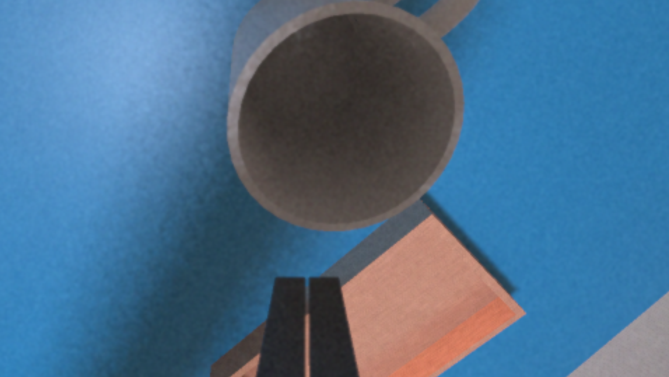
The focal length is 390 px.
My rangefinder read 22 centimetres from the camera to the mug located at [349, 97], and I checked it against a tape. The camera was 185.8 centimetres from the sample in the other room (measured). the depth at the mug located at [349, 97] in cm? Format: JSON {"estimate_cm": 22}
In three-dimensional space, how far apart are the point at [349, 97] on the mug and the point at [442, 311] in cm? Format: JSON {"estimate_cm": 20.7}
